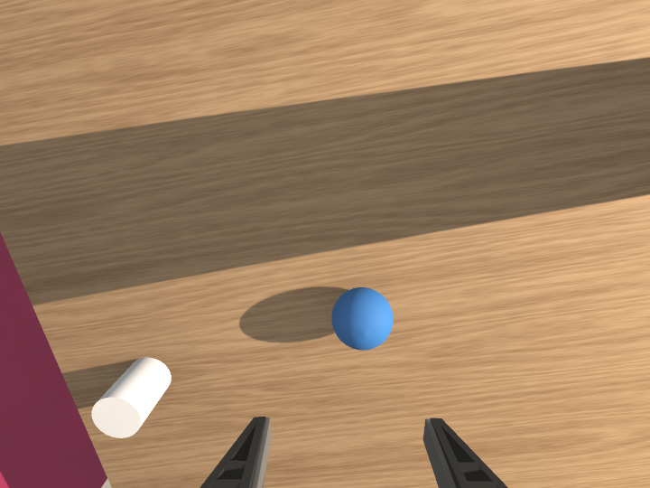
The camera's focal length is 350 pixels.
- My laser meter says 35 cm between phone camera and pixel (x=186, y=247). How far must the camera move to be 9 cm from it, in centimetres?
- 26 cm
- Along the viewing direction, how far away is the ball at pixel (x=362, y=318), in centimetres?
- 30 cm
